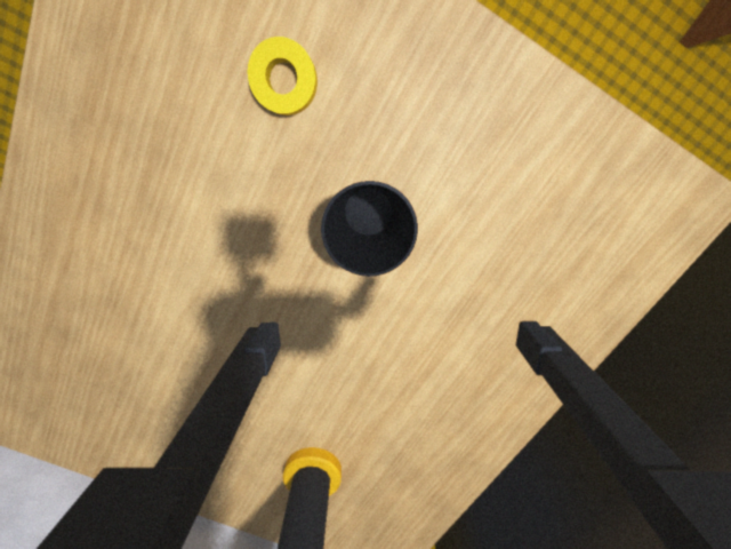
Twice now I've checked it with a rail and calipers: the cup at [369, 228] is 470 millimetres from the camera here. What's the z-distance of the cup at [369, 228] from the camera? 470 millimetres
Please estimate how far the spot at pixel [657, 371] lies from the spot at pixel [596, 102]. approximately 490 millimetres
